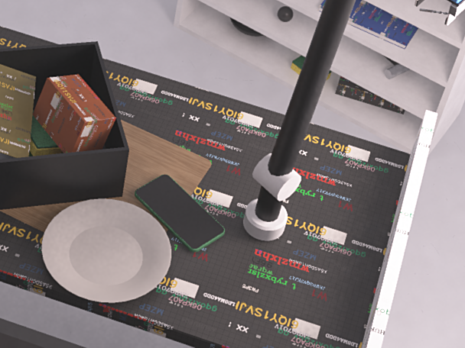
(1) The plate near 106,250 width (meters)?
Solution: 0.21
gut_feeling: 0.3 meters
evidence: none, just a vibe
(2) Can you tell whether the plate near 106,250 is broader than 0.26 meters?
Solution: no
